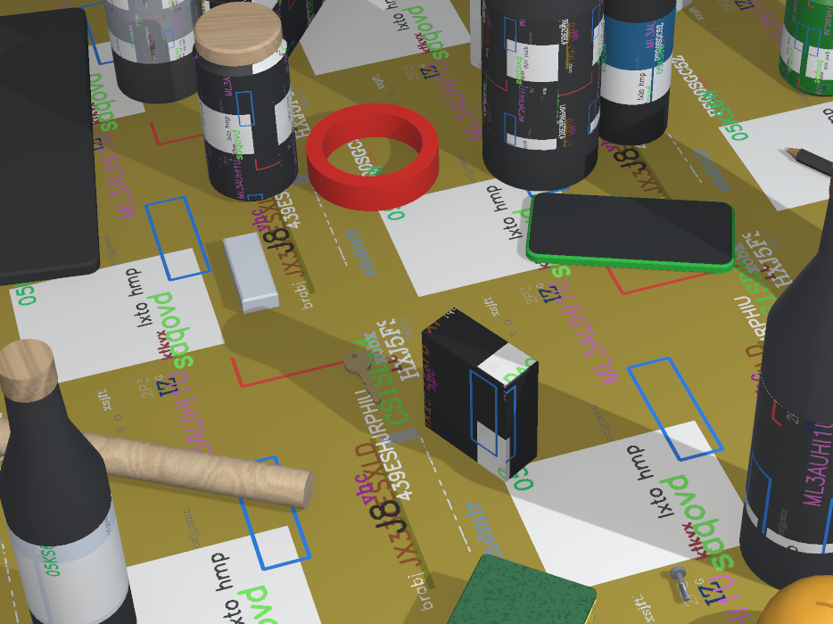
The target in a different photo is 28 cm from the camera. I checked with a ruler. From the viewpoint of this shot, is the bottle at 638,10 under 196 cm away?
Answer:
Yes
